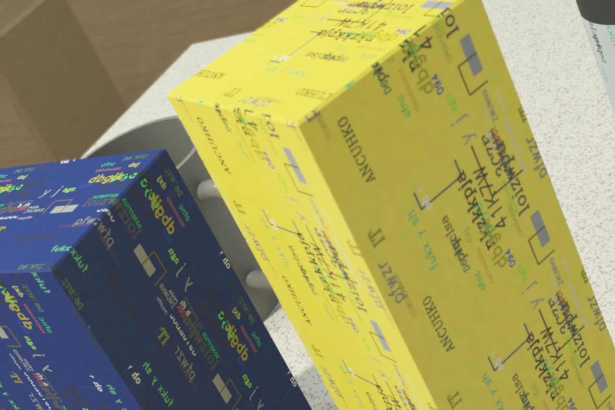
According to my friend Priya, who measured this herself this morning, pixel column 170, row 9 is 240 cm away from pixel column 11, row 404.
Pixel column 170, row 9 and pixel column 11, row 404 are 240 cm apart.
